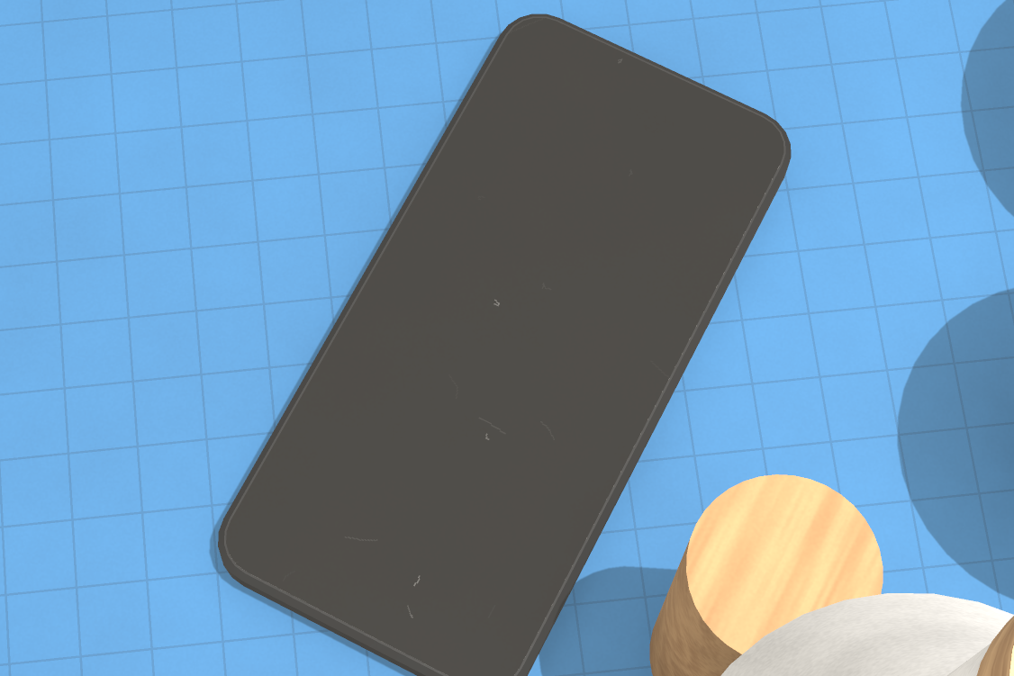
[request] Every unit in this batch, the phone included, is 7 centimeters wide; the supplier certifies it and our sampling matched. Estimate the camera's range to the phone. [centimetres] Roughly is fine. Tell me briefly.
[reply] In camera coordinates, the phone has a depth of 50 centimeters.
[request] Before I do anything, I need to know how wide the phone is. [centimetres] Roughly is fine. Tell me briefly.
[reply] The phone has a width of 7 centimeters.
